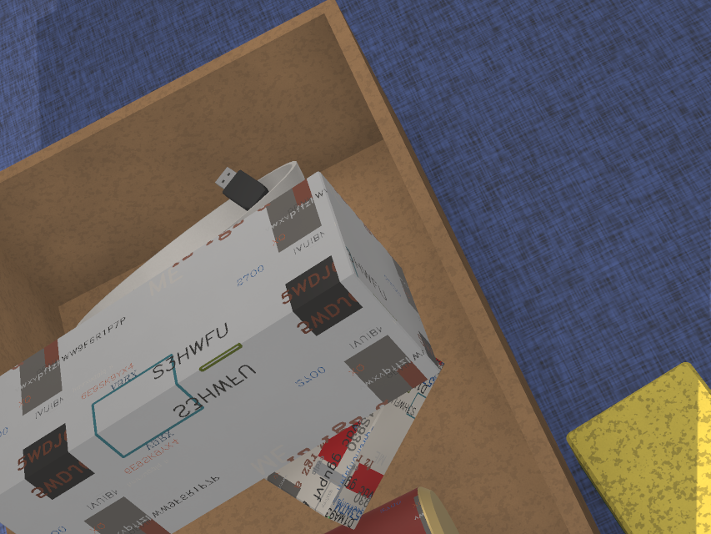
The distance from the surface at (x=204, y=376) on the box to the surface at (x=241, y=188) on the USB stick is 226 mm.
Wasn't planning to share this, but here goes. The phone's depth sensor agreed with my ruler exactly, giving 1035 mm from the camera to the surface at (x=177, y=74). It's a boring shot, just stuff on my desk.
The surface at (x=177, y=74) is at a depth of 1035 mm.
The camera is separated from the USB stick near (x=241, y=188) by 852 mm.
